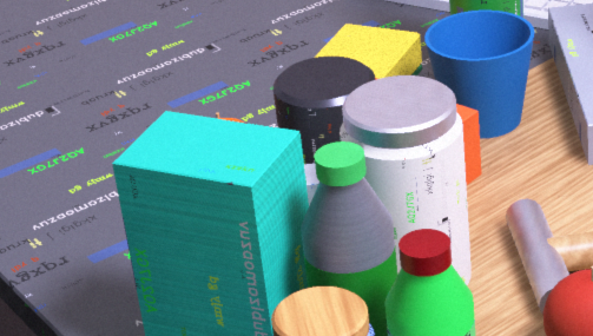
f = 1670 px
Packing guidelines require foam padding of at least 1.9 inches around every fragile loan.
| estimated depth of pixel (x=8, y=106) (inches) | 56.9 |
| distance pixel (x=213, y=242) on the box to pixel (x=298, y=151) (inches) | 3.1 |
